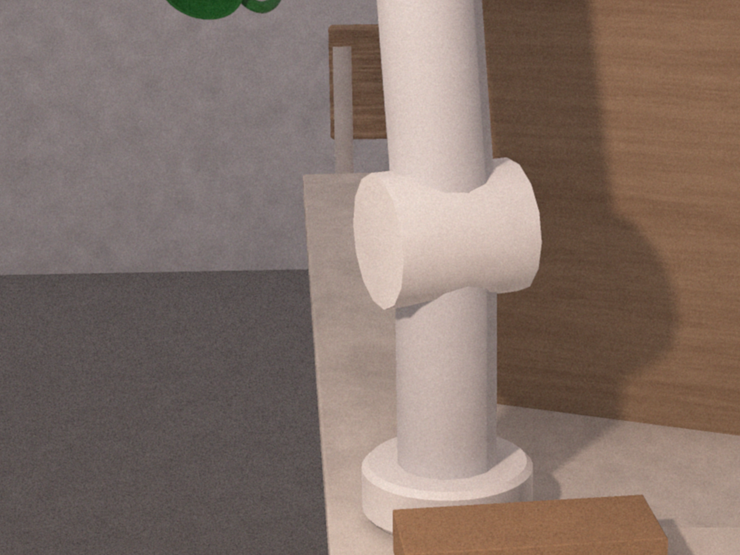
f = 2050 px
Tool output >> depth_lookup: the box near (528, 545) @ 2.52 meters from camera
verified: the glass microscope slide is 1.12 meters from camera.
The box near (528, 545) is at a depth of 2.52 meters.
